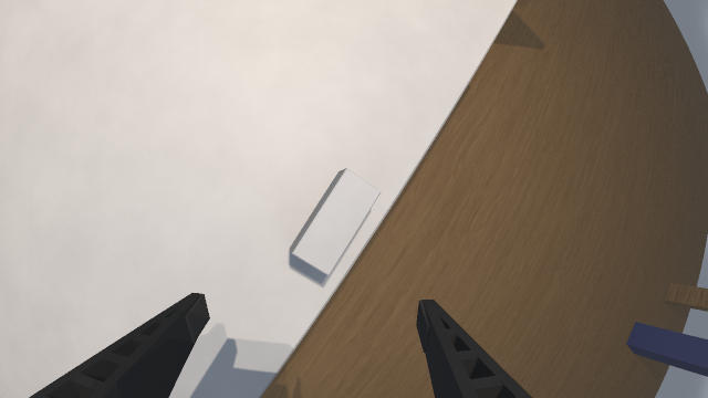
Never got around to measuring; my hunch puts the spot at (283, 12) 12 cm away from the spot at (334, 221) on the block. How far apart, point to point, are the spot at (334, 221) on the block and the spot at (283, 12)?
roughly 16 cm
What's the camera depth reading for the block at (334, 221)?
roughly 19 cm
